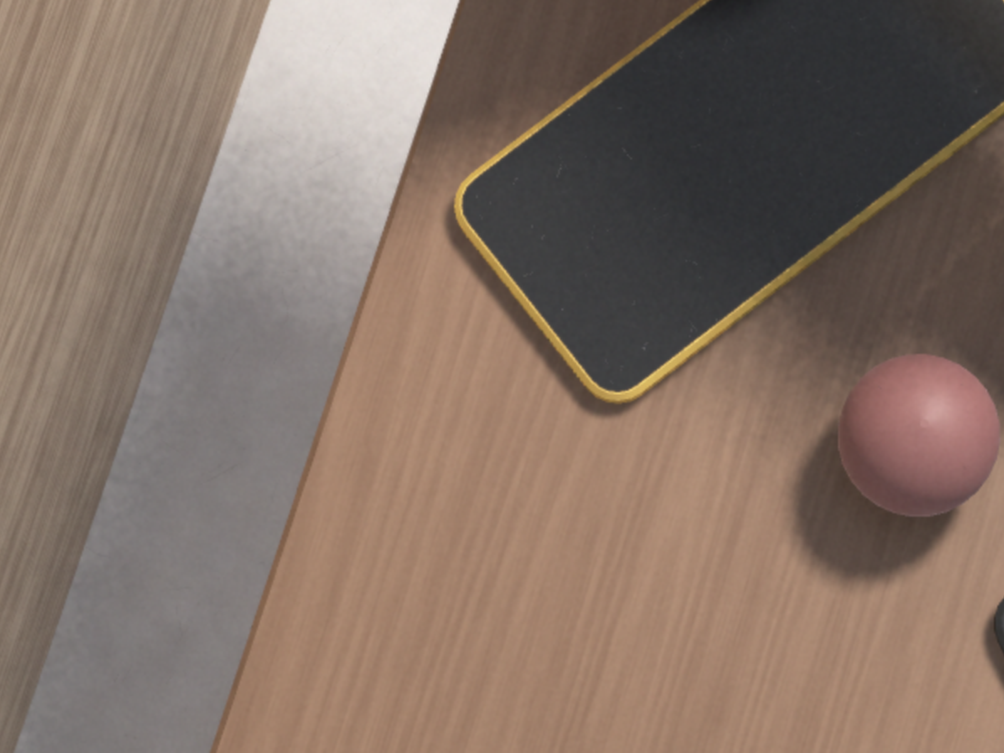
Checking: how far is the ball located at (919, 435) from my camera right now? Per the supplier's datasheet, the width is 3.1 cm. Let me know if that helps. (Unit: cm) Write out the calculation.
Actual size = 3.1 cm (given)
Edge pixels: (838, 435), (999, 435)
Size in the image = 999 - 838 = 161 px
Focal length ≈ 3270 px
Depth = focal length × actual size / size in the image = 3270 × 3.1 / 161 = 63.0 cm
